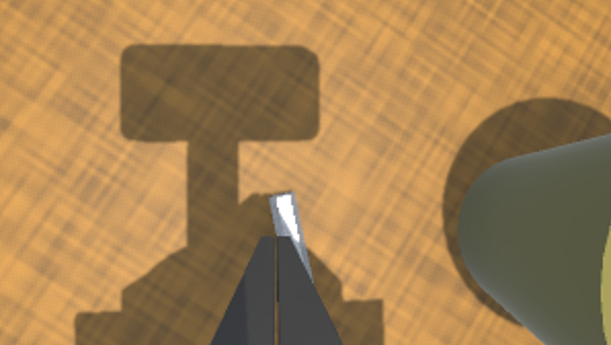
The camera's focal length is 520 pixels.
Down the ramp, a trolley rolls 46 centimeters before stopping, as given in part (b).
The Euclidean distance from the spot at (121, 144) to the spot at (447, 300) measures 12.8 centimeters.
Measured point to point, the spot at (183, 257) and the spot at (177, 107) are 5.1 centimeters apart.
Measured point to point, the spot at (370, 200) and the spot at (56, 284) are 11 centimeters apart.
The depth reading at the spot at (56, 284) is 17.6 centimeters.
